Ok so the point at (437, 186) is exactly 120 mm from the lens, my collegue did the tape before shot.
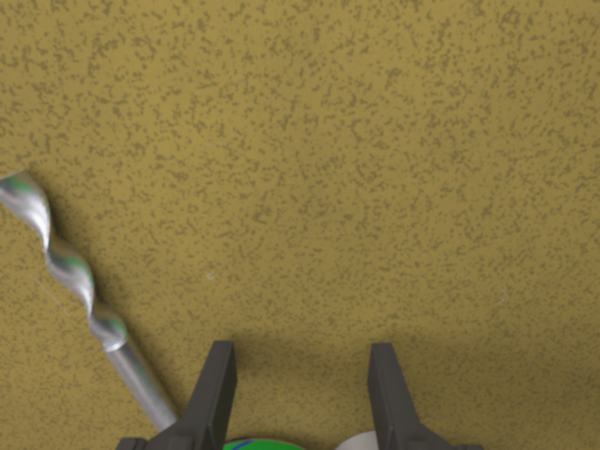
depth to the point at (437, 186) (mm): 120
